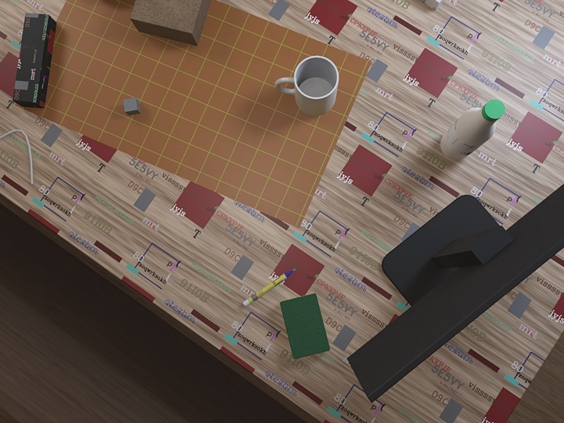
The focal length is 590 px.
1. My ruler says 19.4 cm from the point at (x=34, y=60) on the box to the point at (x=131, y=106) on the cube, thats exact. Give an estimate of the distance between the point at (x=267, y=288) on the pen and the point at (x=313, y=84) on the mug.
37.2 cm.
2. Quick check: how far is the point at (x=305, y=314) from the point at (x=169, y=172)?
34.8 cm.
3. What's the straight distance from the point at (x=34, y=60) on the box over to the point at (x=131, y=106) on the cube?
19.4 cm.
